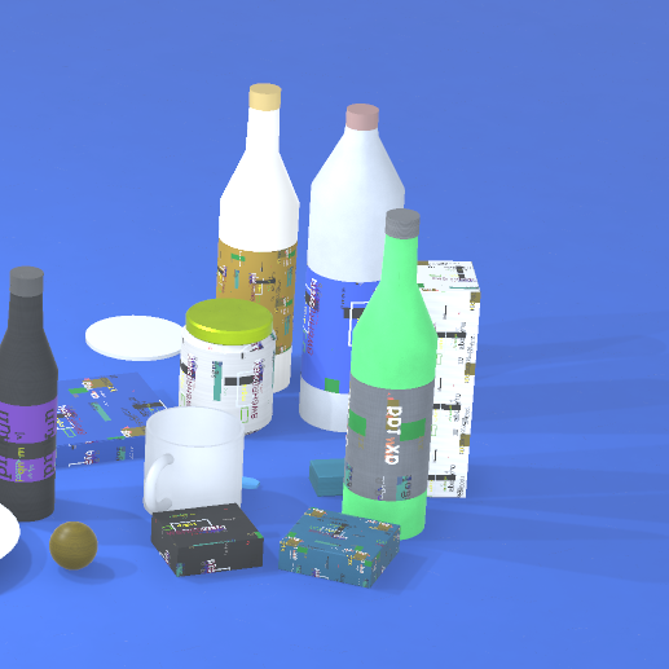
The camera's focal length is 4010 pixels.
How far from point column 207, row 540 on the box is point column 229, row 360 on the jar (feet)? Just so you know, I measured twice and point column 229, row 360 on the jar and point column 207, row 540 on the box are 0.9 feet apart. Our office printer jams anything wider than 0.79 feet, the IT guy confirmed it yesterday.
0.9
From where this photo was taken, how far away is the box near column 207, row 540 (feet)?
11.3
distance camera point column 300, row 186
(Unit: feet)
14.1
